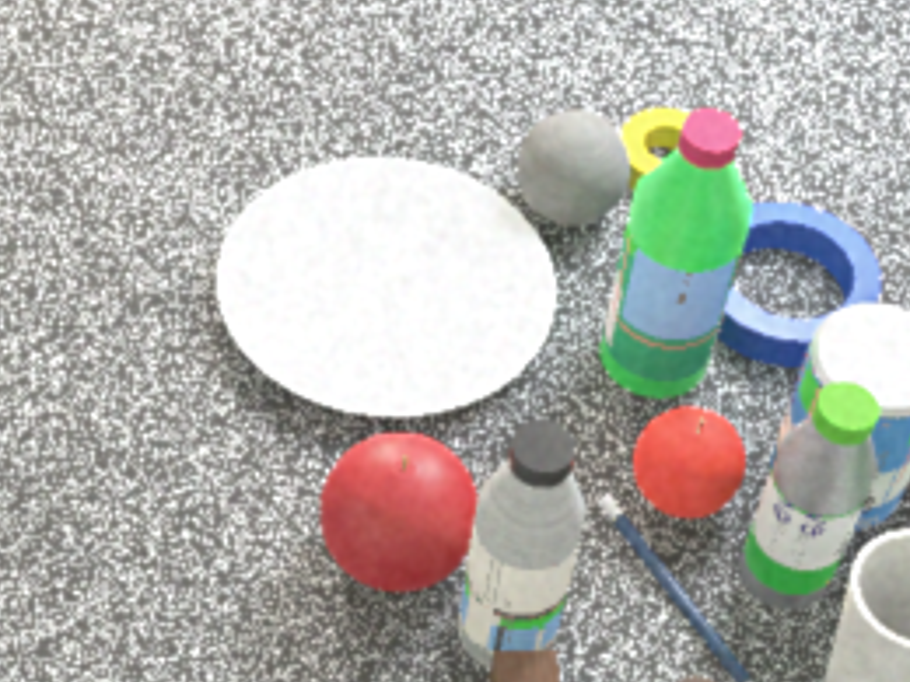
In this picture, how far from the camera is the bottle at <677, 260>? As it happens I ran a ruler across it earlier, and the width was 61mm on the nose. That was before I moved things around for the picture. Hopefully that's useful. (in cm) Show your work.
Real span = 6.1 cm (your figure)
Opposite edges: (625, 237), (736, 269)
Span in pixels = sqrt((736 - 625)**2 + (269 - 237)**2) = 116 px
Focal length ~ 2100 px
Depth = focal length * real span / span in pixels = 2100 * 6.1 / 116 = 110.4 cm
